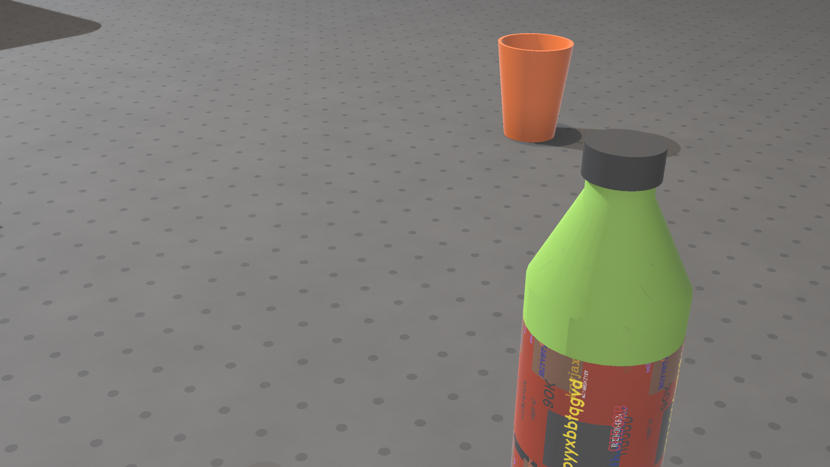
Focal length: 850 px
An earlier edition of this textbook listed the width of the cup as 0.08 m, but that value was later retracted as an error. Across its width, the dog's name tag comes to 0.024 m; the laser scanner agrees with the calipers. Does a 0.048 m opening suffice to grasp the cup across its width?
no

